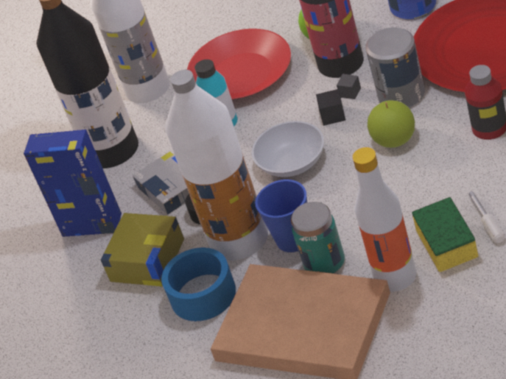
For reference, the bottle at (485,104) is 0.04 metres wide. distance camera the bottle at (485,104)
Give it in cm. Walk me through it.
Physical size = 4.0 cm, as given
Edge pixels: (467, 105), (503, 99)
Size in pixels = sqrt((503 - 467)^2 + (105 - 99)^2) = 36 px
Focal length: about 1530 px
Depth = focal length * physical size / size in pixels = 1530 * 4.0 / 36 = 170.0 cm
